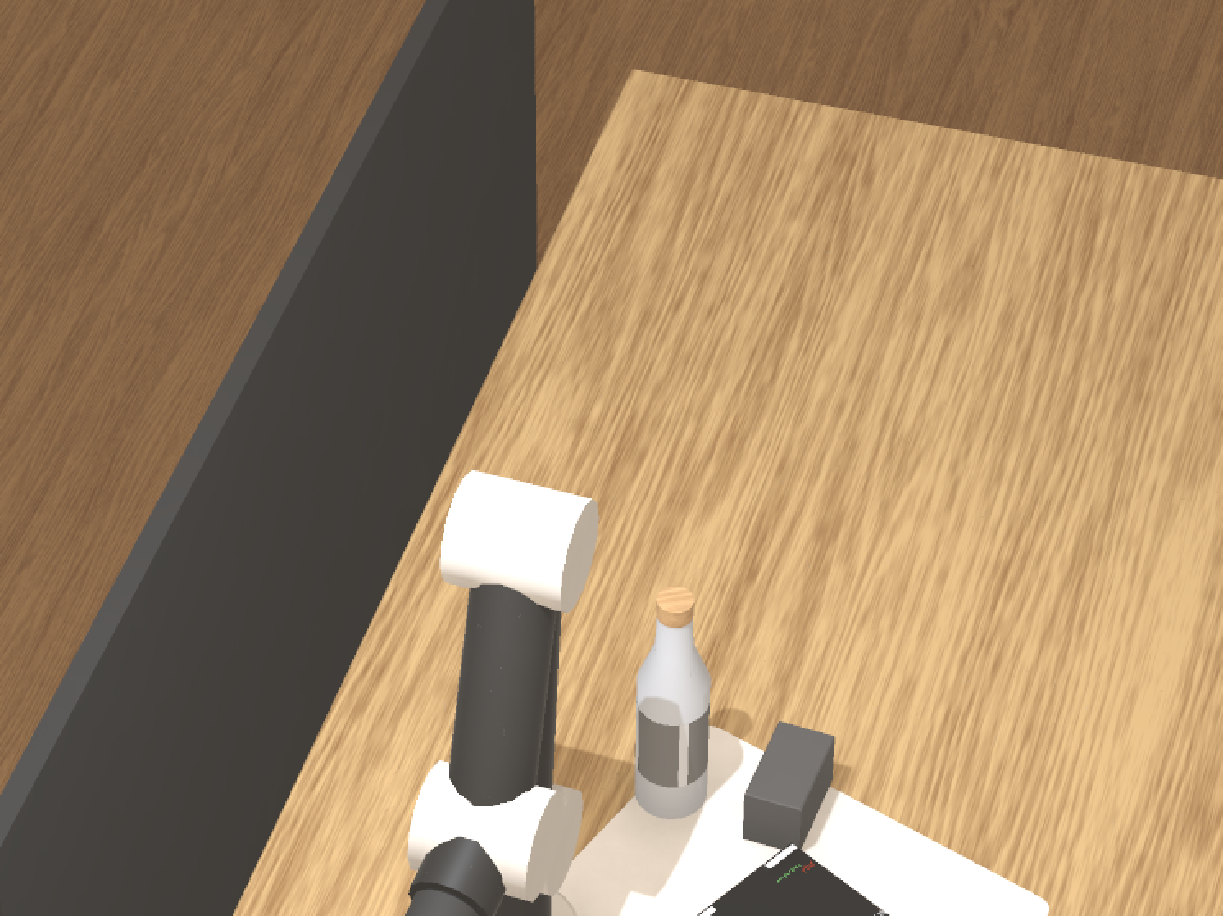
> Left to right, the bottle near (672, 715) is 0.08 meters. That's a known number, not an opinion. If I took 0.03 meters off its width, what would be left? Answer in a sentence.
That comes to 0.05 meters.
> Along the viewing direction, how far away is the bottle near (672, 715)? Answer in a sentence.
That's 4.58 meters.
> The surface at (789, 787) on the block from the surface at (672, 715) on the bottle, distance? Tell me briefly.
0.16 meters
